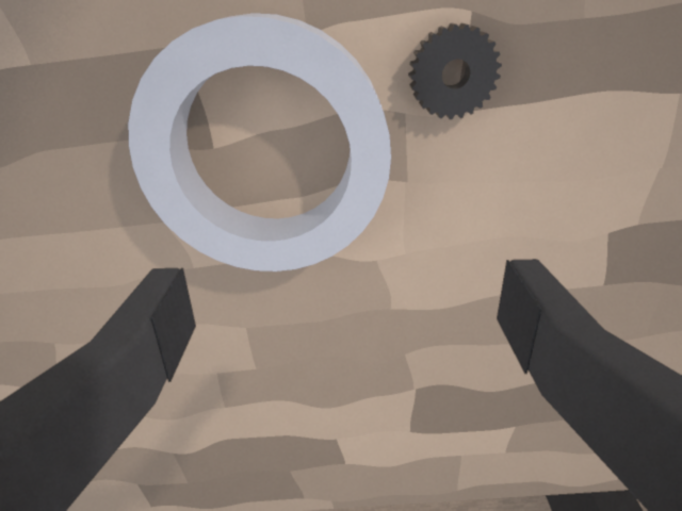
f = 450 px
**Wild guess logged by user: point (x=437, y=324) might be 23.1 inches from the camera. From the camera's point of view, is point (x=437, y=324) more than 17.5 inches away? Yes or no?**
No.

